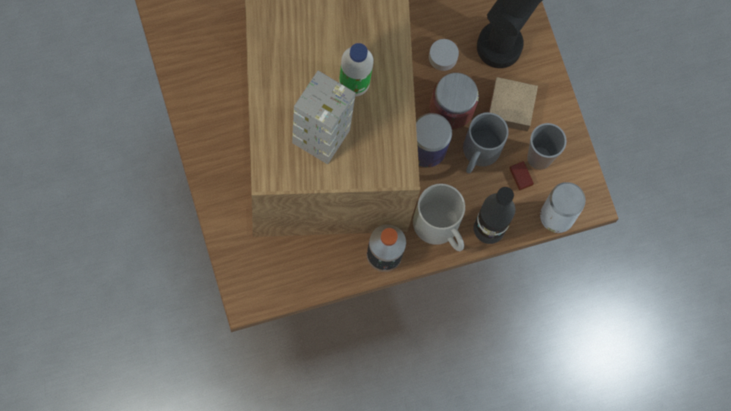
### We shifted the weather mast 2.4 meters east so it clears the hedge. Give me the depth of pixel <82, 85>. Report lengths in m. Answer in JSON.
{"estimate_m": 4.02}

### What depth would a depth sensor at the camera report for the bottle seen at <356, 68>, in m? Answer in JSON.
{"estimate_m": 2.97}

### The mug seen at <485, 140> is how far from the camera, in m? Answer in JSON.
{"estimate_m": 3.37}

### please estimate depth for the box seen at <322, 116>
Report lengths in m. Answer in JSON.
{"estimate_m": 2.86}

